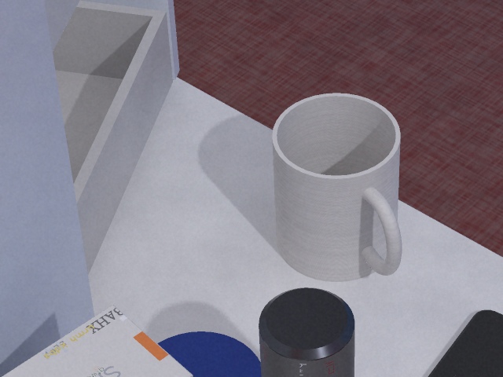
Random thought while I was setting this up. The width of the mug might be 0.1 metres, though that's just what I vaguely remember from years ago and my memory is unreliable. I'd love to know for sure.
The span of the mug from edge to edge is 0.081 metres.
